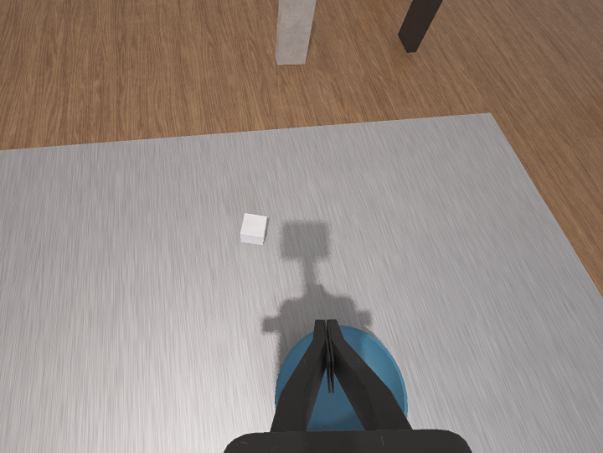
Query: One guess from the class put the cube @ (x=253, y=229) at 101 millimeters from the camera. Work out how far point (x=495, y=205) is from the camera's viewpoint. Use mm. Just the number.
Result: 404
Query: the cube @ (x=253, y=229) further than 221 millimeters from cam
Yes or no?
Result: Yes.
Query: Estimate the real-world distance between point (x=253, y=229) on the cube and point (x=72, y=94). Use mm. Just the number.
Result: 1757
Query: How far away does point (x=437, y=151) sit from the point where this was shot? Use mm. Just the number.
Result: 430
